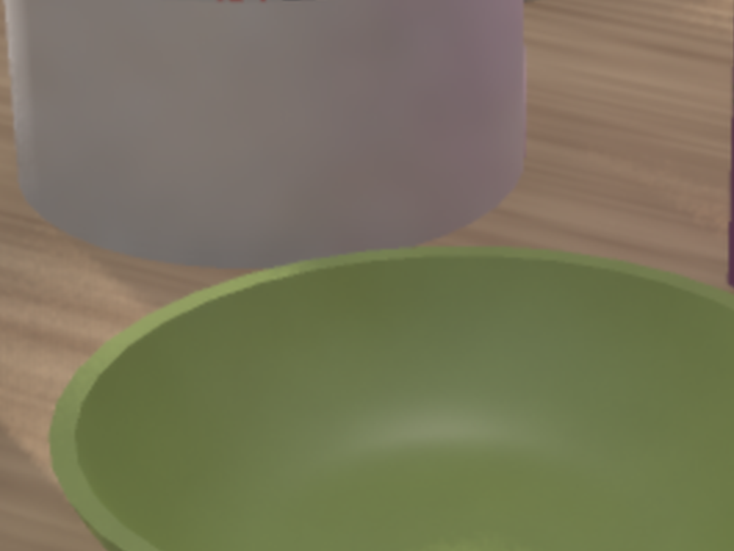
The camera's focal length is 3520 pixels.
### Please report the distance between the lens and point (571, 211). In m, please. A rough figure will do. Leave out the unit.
0.51

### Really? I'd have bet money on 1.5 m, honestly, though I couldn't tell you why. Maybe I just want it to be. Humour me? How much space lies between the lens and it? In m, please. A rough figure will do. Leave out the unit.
0.51

